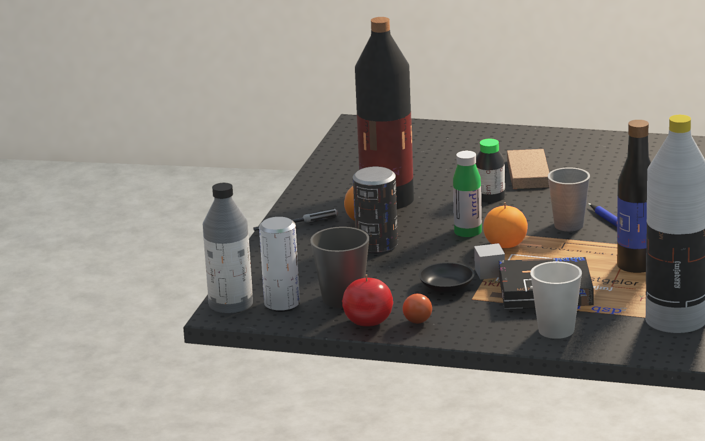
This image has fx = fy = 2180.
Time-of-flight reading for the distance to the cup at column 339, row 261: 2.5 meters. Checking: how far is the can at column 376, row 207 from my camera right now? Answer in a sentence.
The scene depth at the can at column 376, row 207 is 2.64 meters.
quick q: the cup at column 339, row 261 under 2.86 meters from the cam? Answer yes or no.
Yes
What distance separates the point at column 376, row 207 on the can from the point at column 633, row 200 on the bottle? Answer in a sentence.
In the real scene, the point at column 376, row 207 on the can and the point at column 633, row 200 on the bottle are separated by 0.31 meters, point to point.
